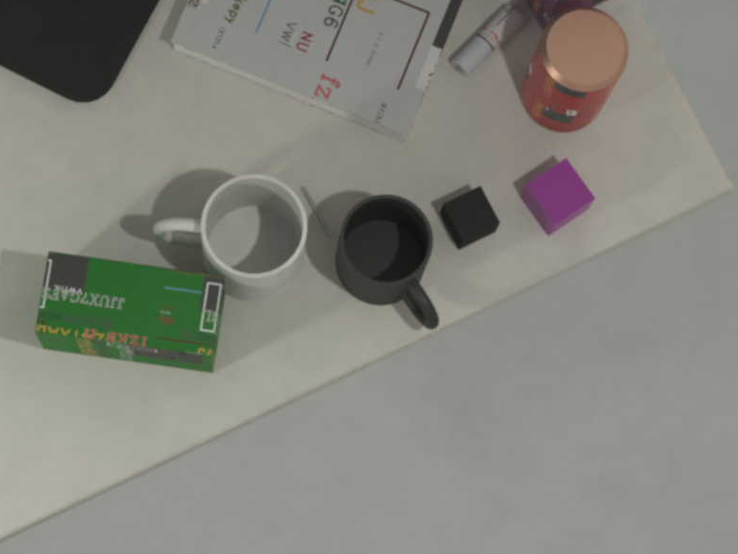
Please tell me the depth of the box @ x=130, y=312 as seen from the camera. ~5.3 ft
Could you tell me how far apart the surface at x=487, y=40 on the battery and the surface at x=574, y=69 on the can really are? ~0.4 ft
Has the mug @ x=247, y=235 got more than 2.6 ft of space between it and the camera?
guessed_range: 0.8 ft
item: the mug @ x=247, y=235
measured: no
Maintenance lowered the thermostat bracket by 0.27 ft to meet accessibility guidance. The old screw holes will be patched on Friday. yes
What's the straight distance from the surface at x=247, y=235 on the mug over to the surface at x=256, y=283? ~0.3 ft
